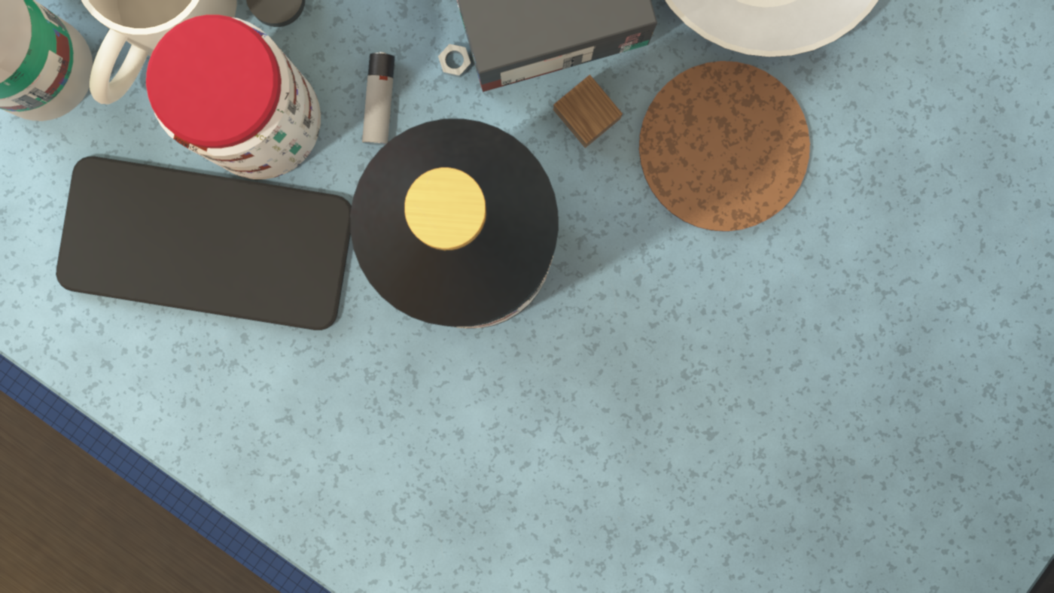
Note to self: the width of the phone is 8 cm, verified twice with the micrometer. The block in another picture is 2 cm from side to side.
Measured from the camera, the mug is 90 cm away.
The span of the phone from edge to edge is 8 cm.
